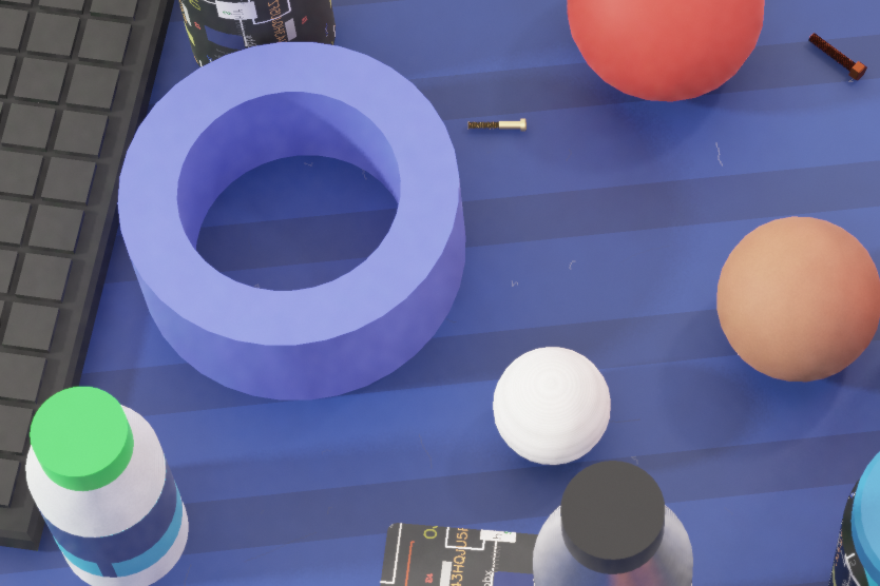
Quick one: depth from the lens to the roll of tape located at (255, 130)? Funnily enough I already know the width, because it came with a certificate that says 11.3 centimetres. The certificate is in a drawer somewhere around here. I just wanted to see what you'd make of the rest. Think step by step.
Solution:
Actual size = 11.3 cm (as stated)
Edges: (136, 273), (457, 167)
Apparent size = √((457 − 136)² + (273 − 167)²) = 338 px
Focal length ≈ 2850 px
Depth = focal length × actual size / apparent size = 2850 × 11.3 / 338 = 95.3 cm
